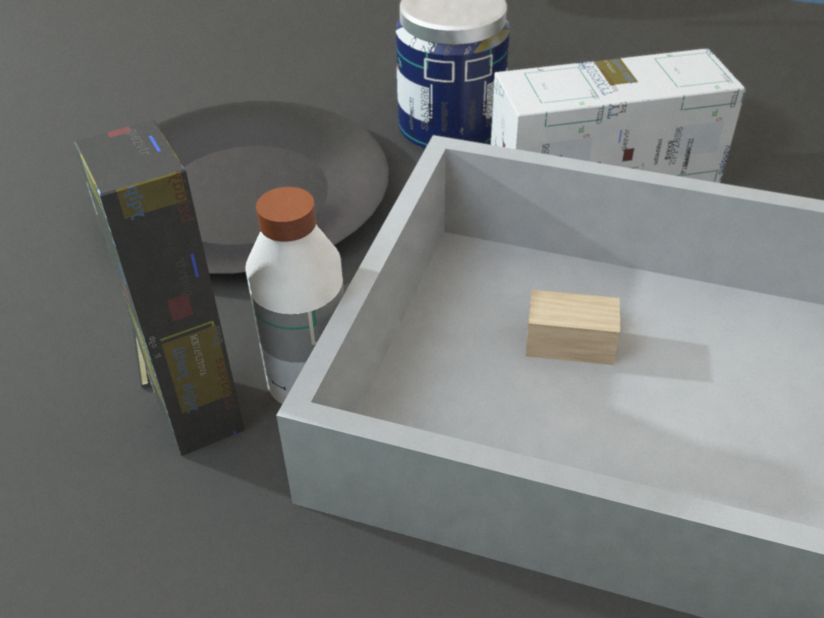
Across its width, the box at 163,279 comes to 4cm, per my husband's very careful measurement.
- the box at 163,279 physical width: 4cm
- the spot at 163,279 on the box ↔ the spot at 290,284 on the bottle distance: 7cm
